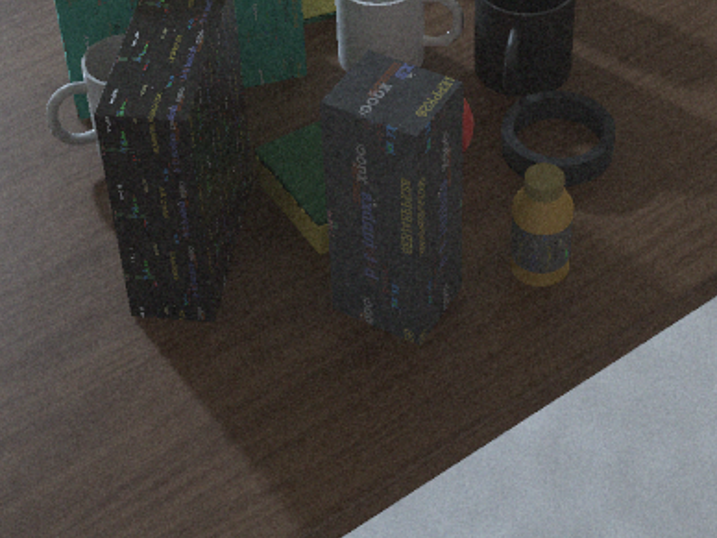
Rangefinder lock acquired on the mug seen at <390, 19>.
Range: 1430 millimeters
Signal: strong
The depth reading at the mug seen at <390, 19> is 1430 millimeters.
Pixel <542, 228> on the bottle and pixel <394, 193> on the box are 148 millimeters apart.
